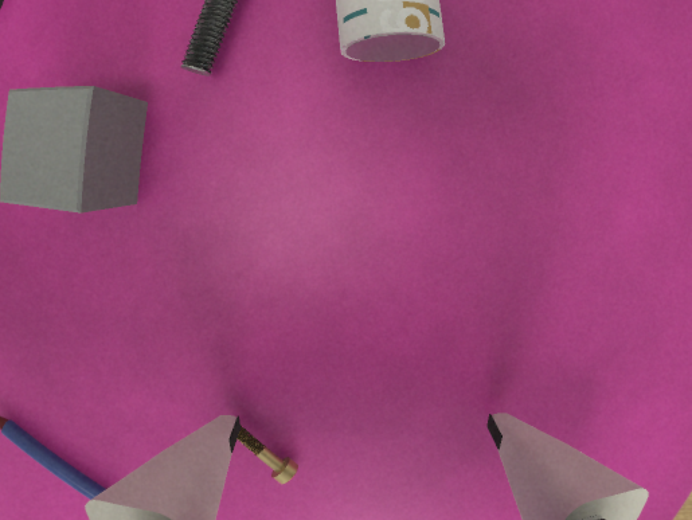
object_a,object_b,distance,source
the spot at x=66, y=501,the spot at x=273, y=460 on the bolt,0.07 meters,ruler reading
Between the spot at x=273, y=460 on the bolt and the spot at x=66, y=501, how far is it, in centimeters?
7 cm

